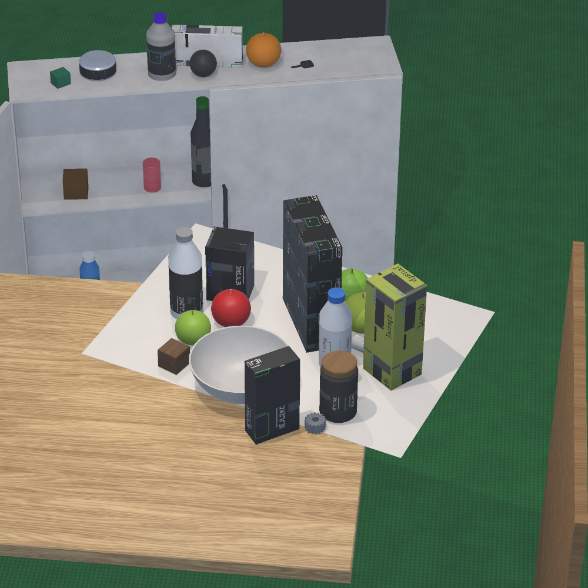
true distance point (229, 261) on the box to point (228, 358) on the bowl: 0.19m
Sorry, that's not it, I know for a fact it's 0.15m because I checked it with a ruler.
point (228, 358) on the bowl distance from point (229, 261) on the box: 0.15m
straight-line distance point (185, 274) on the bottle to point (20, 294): 0.26m
